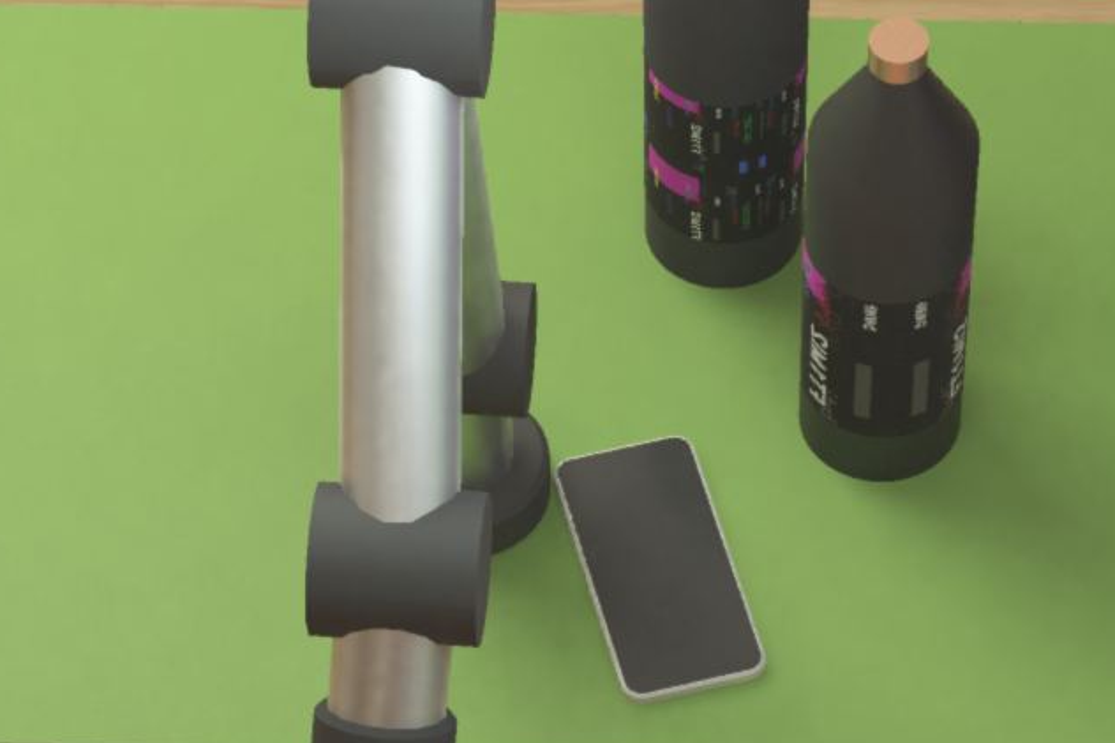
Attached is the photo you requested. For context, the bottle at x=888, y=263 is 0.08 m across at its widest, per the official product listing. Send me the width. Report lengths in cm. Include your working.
Physical span ≈ 8.0 cm (given)
There's nothing to calculate: the width is 8.0 cm.
